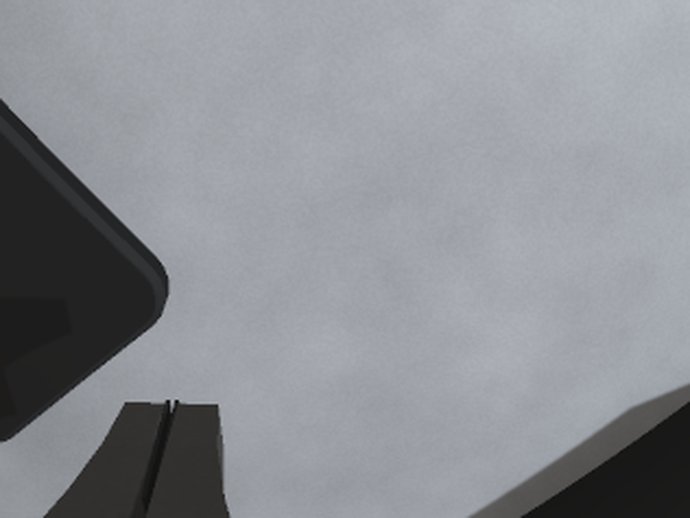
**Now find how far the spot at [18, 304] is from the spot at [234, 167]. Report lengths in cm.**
5.8 centimeters

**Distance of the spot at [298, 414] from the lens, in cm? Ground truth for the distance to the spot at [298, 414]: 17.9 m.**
It looks closer to 17.9 centimeters, so I'd double-check that 17.9 m.

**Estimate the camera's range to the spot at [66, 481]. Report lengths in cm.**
18.9 centimeters

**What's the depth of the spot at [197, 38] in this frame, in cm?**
13.4 centimeters

